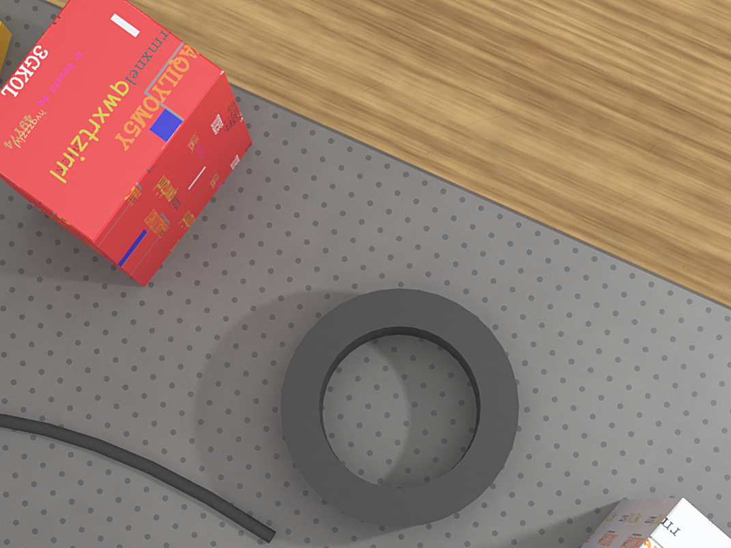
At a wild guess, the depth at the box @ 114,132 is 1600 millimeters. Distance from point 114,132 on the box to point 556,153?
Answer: 987 millimeters
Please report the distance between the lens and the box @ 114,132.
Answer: 837 millimeters
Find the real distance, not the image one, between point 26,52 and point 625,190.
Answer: 863 millimeters
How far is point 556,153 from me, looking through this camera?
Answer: 1784 millimeters
